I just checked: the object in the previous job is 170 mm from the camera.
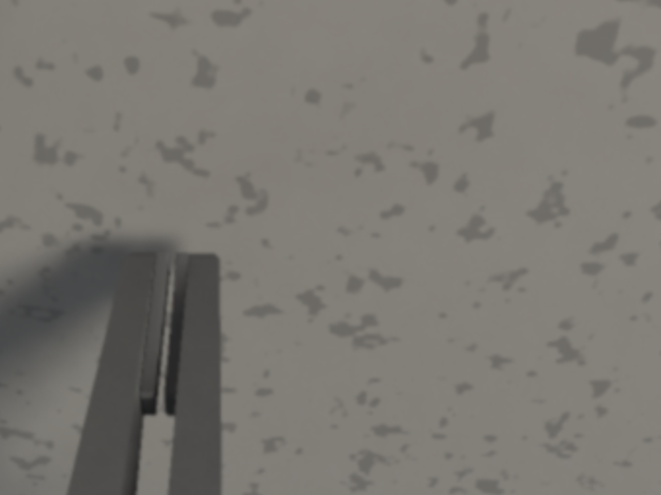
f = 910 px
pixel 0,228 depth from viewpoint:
131 mm.
